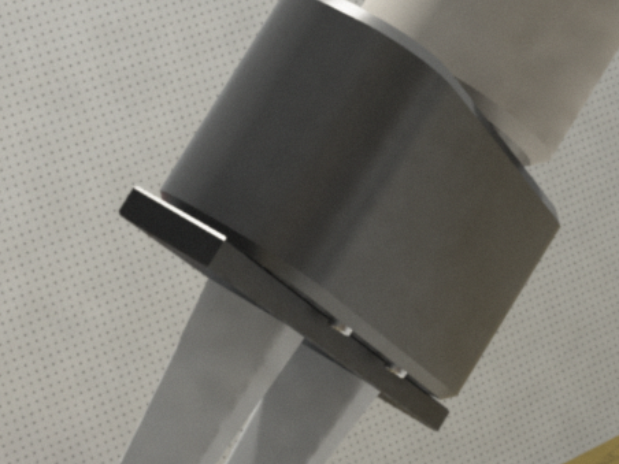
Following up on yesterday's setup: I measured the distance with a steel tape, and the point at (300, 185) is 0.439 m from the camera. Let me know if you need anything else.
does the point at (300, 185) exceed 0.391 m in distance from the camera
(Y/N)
Y
